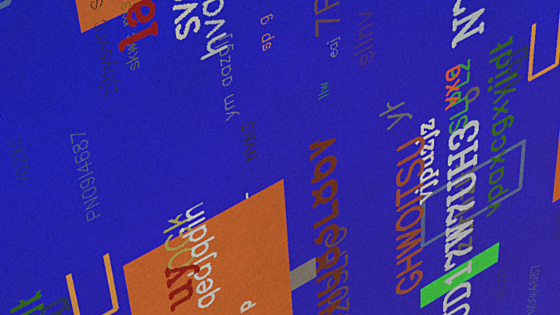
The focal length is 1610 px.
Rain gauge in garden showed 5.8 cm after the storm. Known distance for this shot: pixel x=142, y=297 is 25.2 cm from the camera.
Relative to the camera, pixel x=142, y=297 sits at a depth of 25.2 cm.
